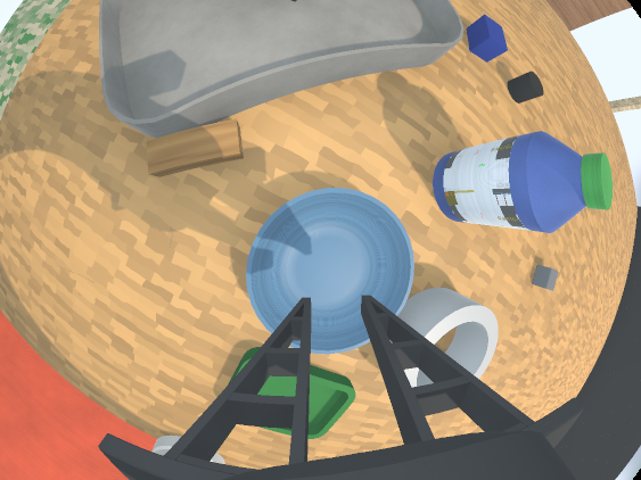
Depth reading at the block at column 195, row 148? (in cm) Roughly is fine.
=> 14
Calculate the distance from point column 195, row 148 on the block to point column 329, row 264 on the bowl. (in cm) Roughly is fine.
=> 12
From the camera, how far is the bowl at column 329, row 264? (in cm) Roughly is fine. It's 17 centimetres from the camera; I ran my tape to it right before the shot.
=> 17
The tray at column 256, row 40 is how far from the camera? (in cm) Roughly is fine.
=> 14
